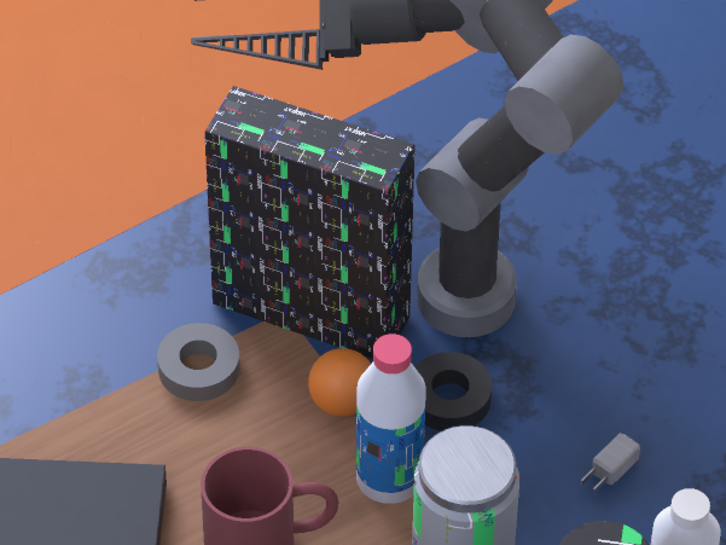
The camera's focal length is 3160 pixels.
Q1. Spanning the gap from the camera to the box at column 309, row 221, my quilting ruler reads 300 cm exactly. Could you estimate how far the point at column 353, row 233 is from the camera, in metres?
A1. 2.99 m

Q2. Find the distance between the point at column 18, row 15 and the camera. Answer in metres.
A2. 4.66 m

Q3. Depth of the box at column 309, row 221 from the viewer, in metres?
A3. 3 m

